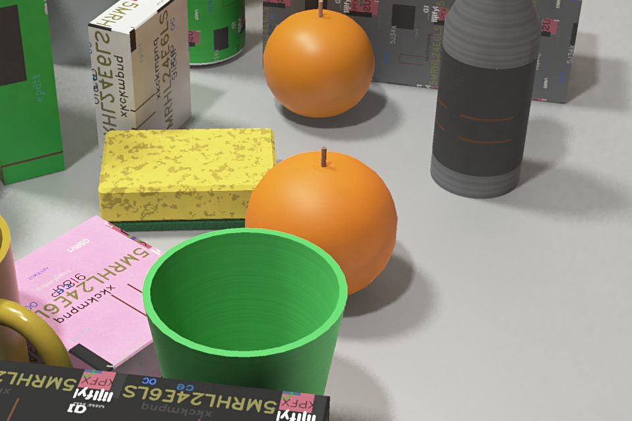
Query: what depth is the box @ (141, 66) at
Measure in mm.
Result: roughly 655 mm
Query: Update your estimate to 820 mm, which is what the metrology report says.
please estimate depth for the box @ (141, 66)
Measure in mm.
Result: 820 mm
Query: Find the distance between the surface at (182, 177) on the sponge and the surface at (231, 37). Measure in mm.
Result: roughly 226 mm
